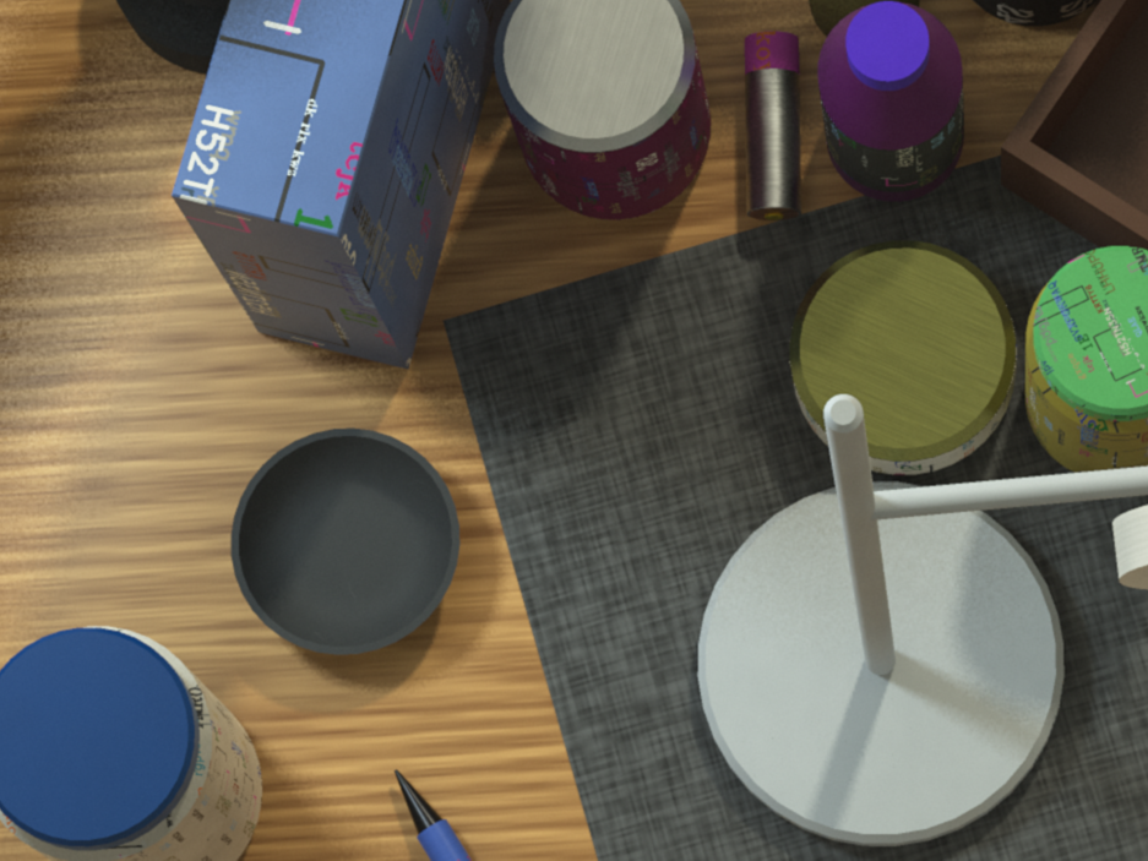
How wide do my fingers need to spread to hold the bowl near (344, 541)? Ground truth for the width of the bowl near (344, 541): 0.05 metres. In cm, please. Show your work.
Physical span = 5.0 cm (as stated)
No estimate is needed, so the answer is 5.0 cm.
